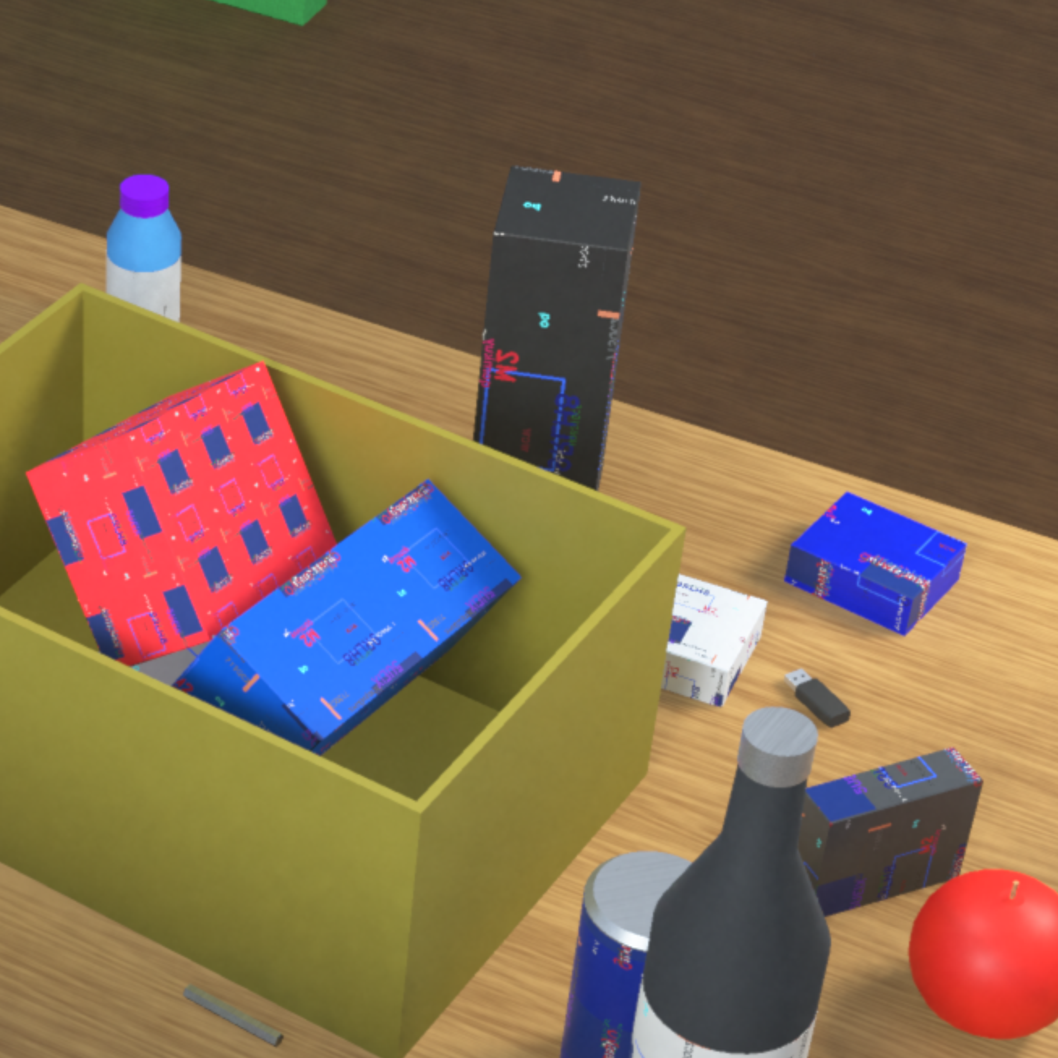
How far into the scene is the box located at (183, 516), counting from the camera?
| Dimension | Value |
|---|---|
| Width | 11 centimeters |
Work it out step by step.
Real size = 11.0 cm (from the question)
Endpoints: (142, 412), (229, 623)
Size in the image = sqrt((229 - 142)**2 + (623 - 412)**2) = 228 px
Focal length ~ 3060 px
Distance from the camera = focal length * real size / size in the image = 3060 * 11.0 / 228 = 147.6 cm
